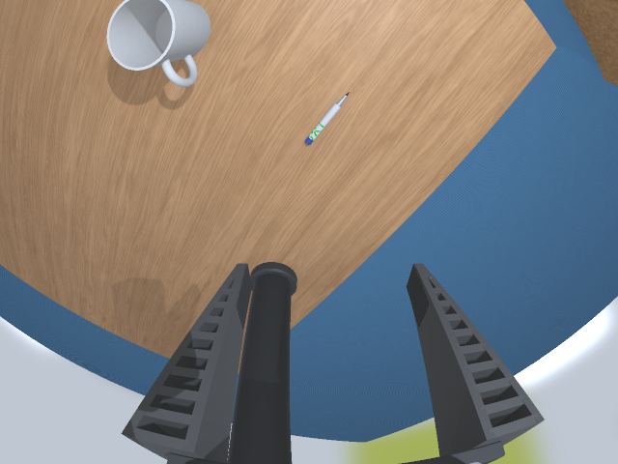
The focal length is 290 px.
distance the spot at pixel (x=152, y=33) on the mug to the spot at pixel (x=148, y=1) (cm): 7.5
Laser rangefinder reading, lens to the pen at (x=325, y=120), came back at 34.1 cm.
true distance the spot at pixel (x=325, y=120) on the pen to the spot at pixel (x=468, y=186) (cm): 120.8
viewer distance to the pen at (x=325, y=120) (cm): 34.1
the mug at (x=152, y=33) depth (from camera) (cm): 25.8
